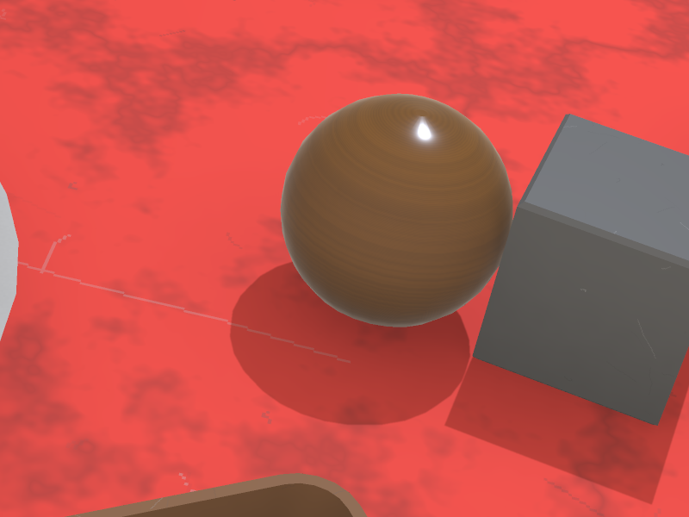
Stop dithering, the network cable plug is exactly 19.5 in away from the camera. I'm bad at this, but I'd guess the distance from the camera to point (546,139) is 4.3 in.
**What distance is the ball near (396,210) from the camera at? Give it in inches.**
14.1 in.

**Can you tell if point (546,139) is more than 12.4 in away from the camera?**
Yep.

